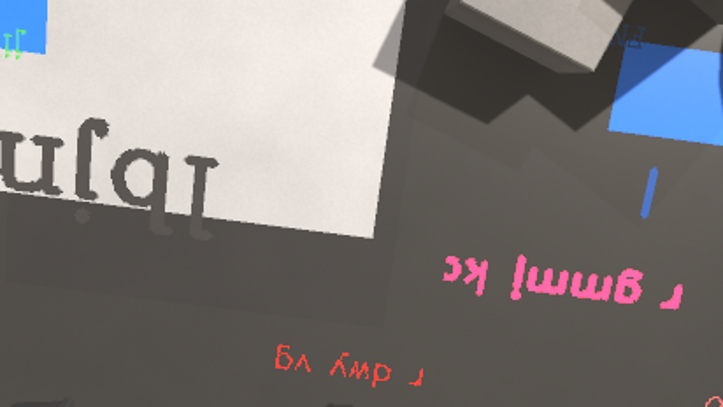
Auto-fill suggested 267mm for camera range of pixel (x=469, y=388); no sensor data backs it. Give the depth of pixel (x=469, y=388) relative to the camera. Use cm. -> It's about 22.2 centimetres away.
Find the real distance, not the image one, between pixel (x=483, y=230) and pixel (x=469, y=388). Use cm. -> About 5.2 centimetres apart.
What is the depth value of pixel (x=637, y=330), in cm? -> The camera is 21.9 centimetres from pixel (x=637, y=330).
